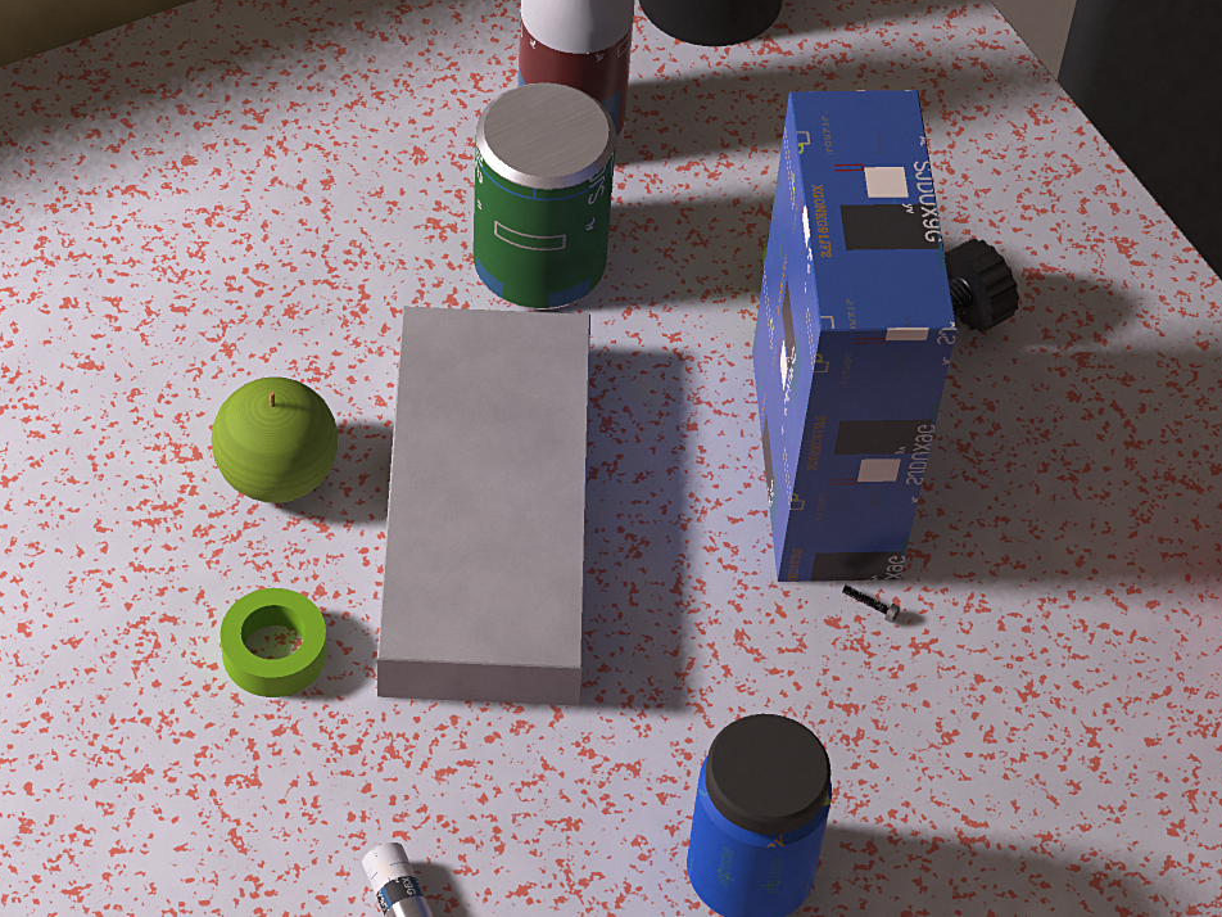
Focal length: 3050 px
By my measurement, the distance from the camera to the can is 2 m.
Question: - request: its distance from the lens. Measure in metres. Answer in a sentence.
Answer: You said it's 2 m.

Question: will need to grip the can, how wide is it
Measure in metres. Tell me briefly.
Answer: 0.09 m wide.

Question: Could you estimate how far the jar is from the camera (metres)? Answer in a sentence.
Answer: It's 1.72 m away.

